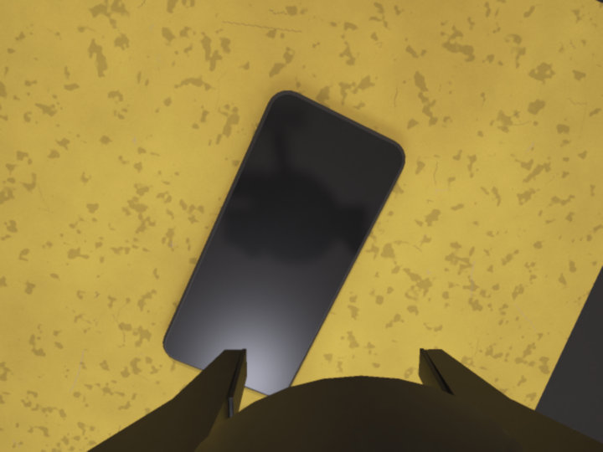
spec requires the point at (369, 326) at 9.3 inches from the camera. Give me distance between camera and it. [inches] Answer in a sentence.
The depth is 10 inches.

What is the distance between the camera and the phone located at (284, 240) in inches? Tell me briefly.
9.2 inches or so.

